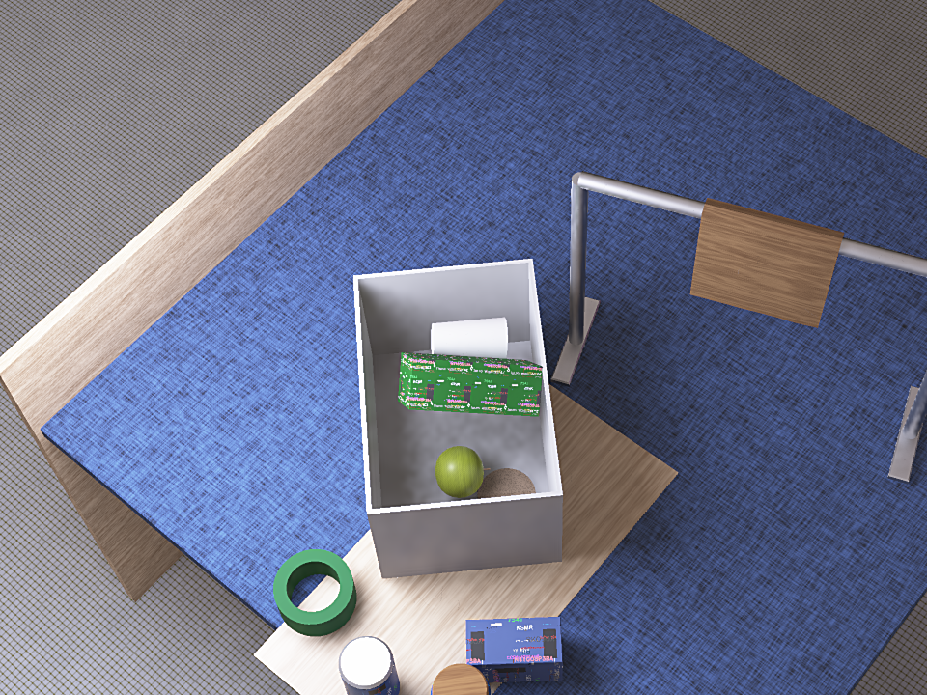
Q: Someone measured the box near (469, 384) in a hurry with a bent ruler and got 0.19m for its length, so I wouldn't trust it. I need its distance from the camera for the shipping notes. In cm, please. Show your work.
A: True span ≈ 19.4 cm
Edges: (400, 380), (539, 389)
Span in the image = √((539 − 400)² + (389 − 380)²) = 139 px
Focal length ≈ 1580 px
Depth = focal length × true span ÷ span in the image = 1580 × 19.4 ÷ 139 = 220.5 cm
